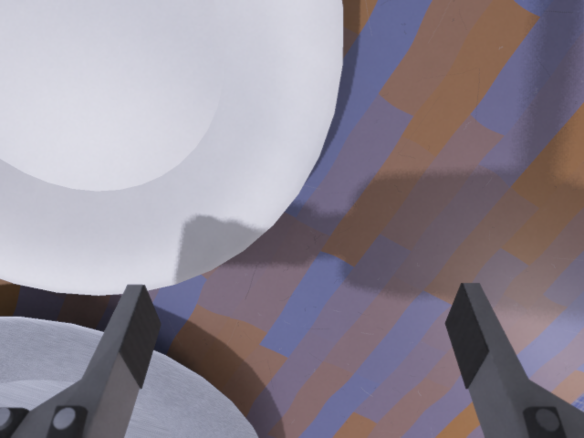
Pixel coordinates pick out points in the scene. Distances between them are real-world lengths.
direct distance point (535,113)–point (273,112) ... 103 millimetres
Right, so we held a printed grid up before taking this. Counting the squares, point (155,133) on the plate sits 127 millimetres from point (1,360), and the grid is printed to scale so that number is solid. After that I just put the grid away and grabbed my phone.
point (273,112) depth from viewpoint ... 139 millimetres
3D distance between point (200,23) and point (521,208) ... 148 millimetres
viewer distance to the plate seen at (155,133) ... 147 millimetres
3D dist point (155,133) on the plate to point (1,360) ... 127 millimetres
